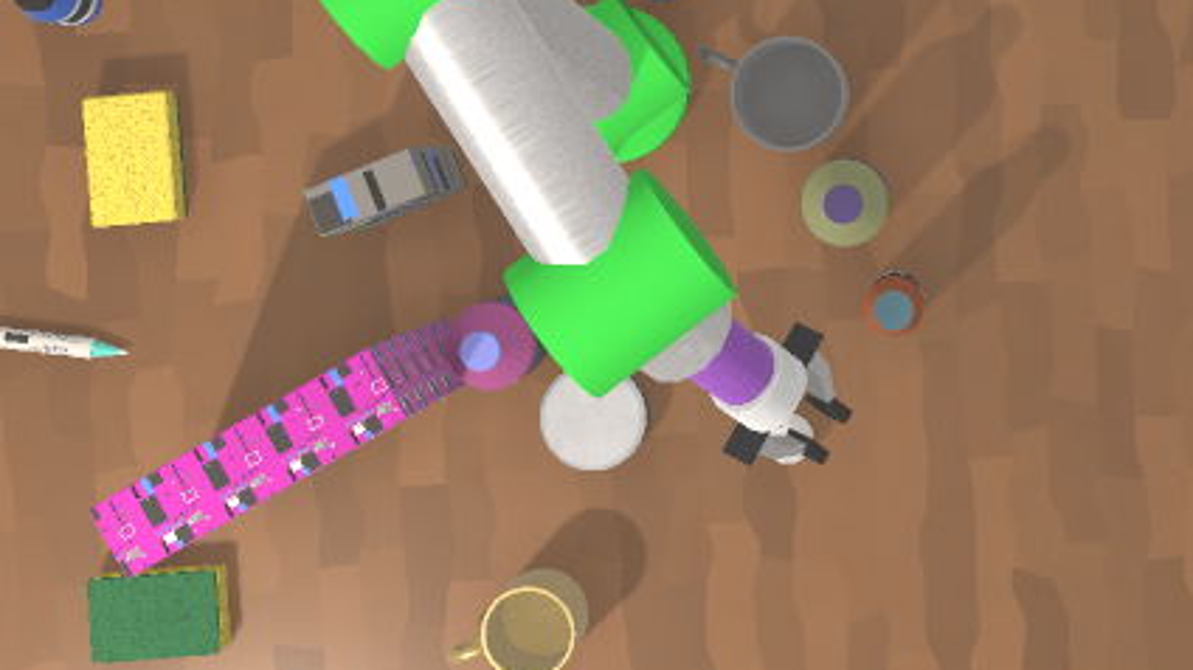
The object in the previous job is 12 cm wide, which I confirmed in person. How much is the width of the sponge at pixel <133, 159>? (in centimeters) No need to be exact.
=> ~7 cm
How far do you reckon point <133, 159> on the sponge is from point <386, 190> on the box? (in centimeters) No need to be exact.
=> ~27 cm
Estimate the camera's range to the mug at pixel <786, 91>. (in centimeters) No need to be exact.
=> ~202 cm
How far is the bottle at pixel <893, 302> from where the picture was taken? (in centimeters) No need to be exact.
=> ~188 cm
